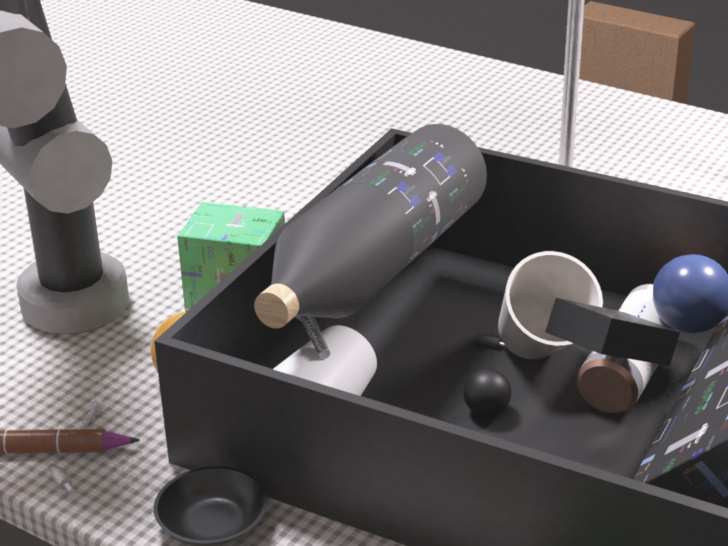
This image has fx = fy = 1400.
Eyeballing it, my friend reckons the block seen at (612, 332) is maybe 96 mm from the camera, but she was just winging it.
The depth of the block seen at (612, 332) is 1058 mm.
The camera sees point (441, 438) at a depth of 974 mm.
